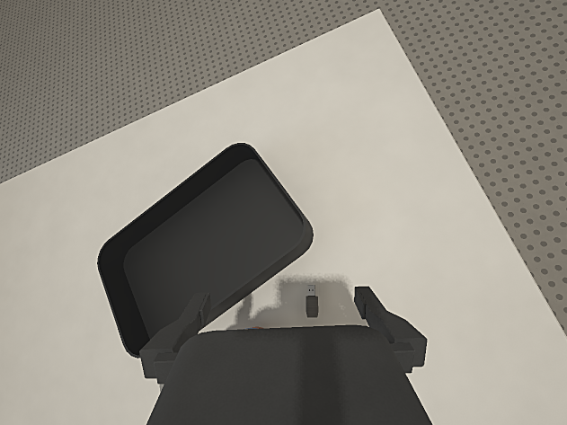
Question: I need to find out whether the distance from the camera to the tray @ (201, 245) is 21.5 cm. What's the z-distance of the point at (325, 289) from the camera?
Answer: About 32.4 cm

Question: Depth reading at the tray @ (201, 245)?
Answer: About 38.2 cm

